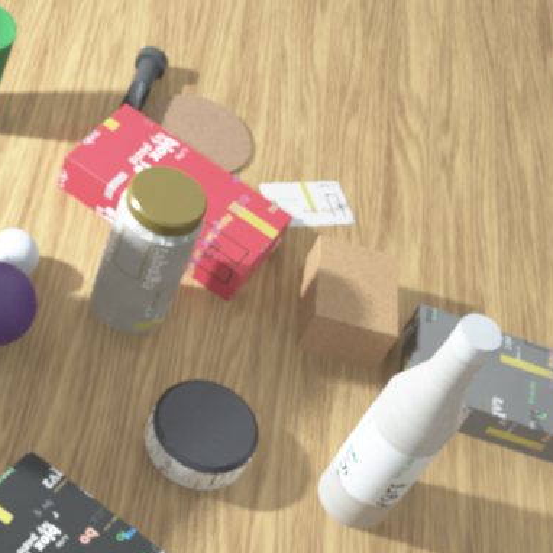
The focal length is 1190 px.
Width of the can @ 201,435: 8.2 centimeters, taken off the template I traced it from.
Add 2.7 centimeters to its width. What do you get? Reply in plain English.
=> It works out to 10.9 centimeters.
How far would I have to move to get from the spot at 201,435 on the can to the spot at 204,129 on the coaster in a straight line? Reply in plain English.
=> Straight line: 36.9 centimeters.
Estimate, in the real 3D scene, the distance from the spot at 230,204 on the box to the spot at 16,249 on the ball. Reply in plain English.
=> Straight line: 20.3 centimeters.
